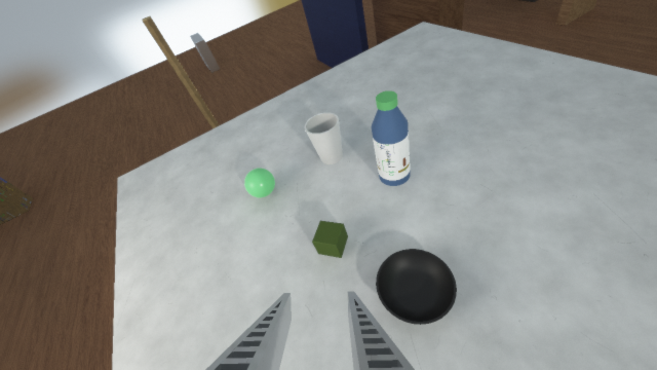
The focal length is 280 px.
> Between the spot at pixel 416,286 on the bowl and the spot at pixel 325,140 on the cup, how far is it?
approximately 28.6cm
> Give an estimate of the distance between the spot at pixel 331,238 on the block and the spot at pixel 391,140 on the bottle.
approximately 17.1cm
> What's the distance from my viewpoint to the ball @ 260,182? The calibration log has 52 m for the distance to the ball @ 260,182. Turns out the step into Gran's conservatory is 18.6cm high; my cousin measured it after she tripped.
I think there's been a mix-up: it looks like 51.6cm, not 52 m.
